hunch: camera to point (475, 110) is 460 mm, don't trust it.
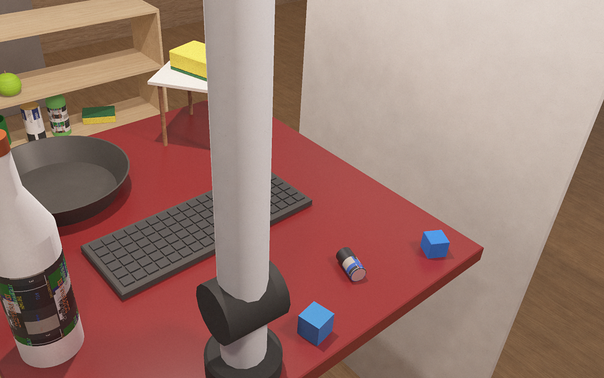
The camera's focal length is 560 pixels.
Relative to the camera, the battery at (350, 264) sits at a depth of 822 mm.
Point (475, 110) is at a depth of 1102 mm.
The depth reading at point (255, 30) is 424 mm.
